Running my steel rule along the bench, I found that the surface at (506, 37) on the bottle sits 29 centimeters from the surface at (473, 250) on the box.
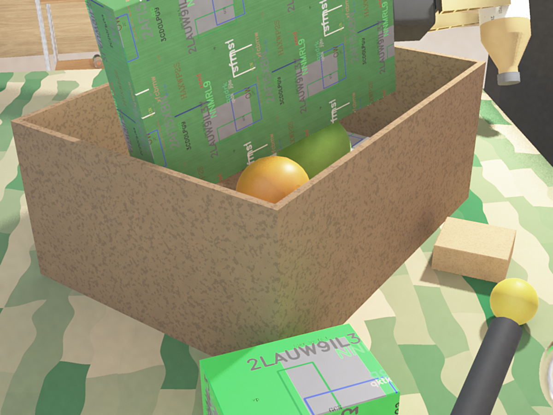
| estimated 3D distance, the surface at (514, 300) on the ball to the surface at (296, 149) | 18 centimeters |
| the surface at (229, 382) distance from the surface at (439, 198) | 27 centimeters |
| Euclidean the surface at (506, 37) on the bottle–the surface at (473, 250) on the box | 29 centimeters |
